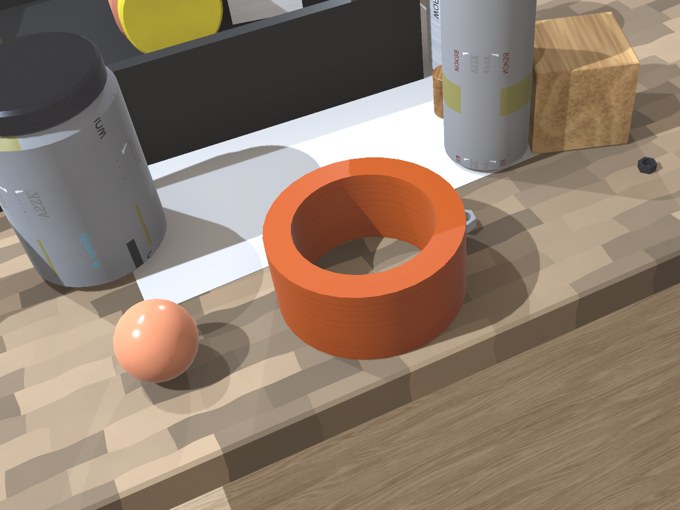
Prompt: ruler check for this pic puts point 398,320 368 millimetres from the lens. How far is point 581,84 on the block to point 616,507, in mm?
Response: 626 millimetres

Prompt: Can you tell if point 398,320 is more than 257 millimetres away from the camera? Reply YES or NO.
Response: YES

